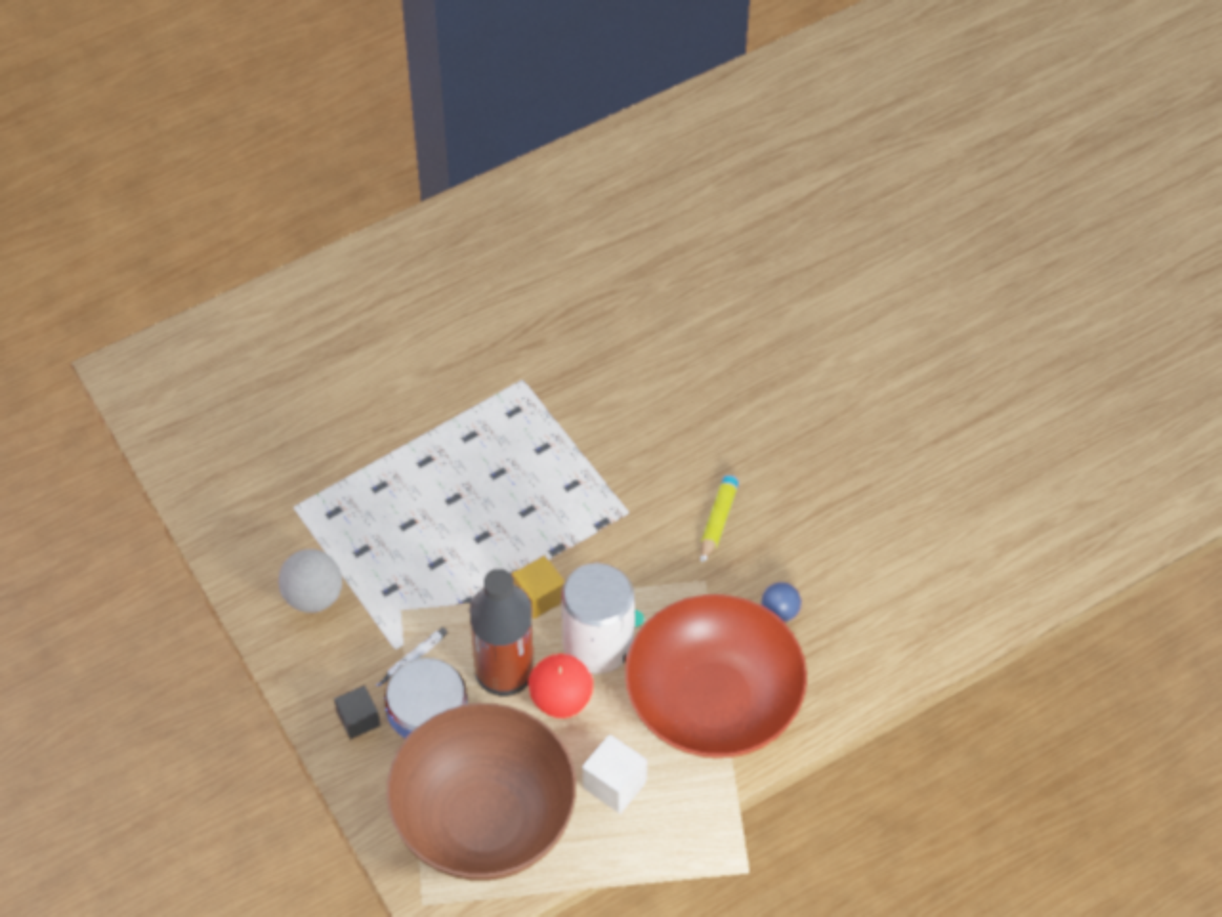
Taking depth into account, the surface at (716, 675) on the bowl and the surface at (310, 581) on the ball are 0.43 m apart.
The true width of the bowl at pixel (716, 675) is 0.19 m.
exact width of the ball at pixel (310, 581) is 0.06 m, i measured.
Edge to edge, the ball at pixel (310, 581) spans 0.06 m.
